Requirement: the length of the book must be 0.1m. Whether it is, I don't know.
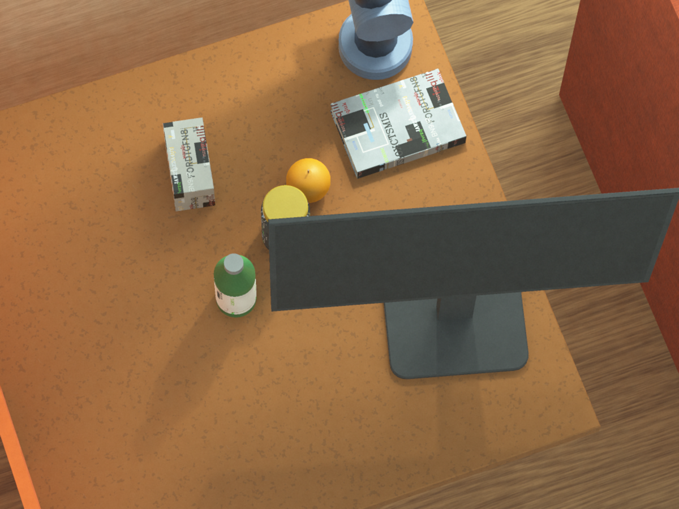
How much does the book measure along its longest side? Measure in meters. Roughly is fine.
It comes to about 0.2m.
